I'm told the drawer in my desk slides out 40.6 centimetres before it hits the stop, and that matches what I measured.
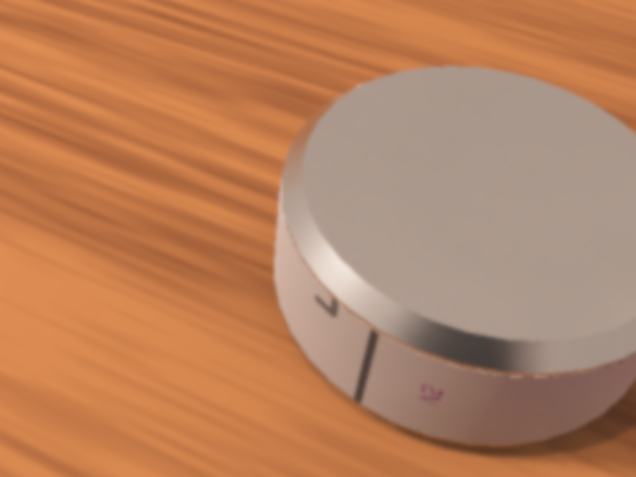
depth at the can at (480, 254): 15.4 centimetres
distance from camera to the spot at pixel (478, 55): 25.6 centimetres
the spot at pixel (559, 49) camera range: 26.1 centimetres
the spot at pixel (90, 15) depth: 25.3 centimetres
